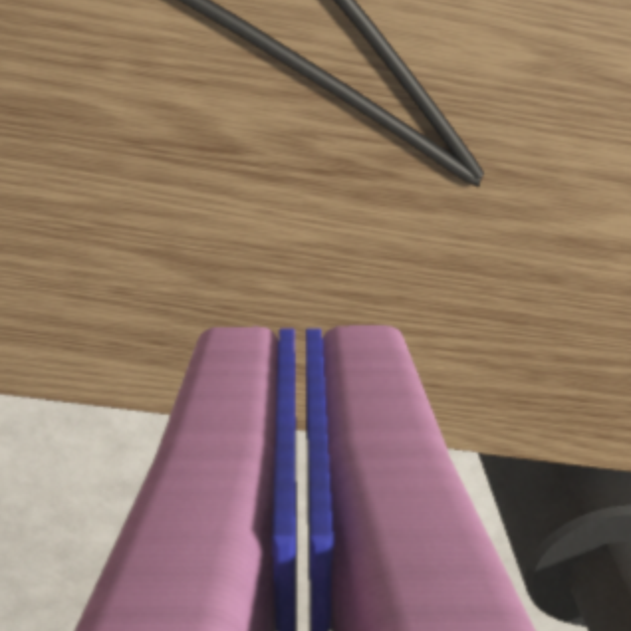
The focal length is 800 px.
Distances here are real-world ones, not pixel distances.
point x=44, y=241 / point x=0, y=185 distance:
2.8 centimetres
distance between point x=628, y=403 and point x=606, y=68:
16.7 centimetres
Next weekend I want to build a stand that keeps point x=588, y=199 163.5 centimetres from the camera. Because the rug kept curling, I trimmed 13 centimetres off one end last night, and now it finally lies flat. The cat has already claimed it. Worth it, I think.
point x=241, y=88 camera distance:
29.6 centimetres
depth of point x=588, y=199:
33.1 centimetres
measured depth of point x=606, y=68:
30.2 centimetres
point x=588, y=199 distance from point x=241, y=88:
14.9 centimetres
